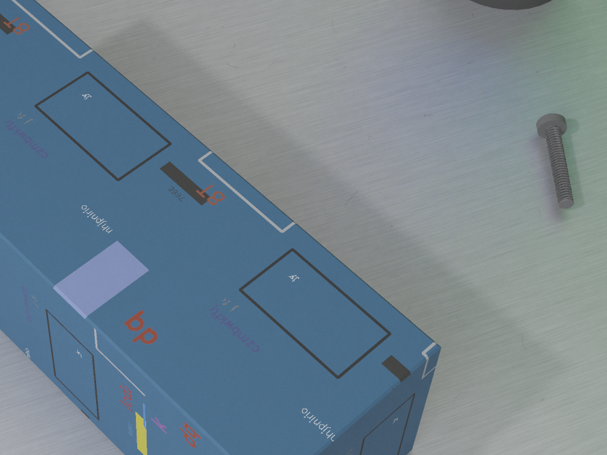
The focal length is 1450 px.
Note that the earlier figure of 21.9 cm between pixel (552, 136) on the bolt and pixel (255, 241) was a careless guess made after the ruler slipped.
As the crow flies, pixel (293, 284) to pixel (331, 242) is 9.5 cm.
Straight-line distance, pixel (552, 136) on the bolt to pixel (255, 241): 16.2 cm.
